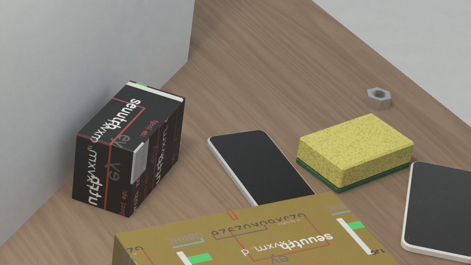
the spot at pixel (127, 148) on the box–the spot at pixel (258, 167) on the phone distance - 17 centimeters.
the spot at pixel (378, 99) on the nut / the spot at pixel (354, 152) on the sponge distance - 15 centimeters.
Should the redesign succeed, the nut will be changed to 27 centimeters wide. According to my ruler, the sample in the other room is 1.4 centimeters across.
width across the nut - 3 centimeters.
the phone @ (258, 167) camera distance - 142 centimeters.
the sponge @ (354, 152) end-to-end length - 11 centimeters.
